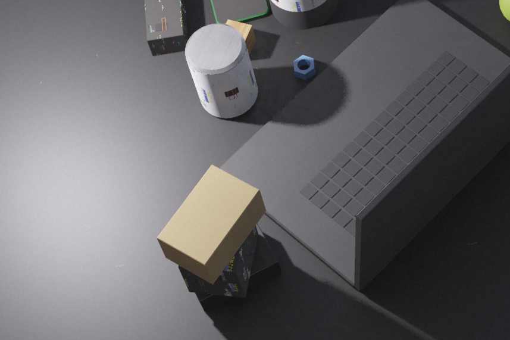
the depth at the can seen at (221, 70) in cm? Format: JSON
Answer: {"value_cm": 180}
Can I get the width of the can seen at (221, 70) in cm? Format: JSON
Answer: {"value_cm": 7}
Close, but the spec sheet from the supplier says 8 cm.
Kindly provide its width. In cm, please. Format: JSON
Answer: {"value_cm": 8}
